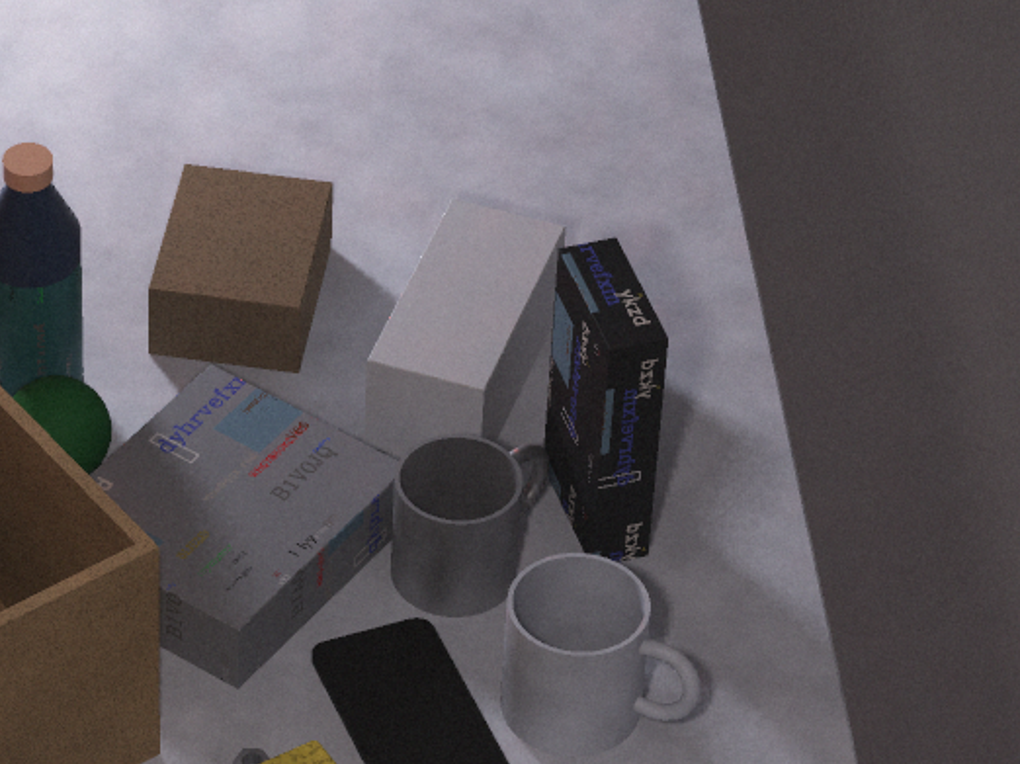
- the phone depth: 2.9 metres.
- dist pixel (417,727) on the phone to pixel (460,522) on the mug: 0.12 metres.
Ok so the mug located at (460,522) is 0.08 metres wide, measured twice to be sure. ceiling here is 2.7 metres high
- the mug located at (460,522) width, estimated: 0.08 metres.
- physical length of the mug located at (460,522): 0.11 metres.
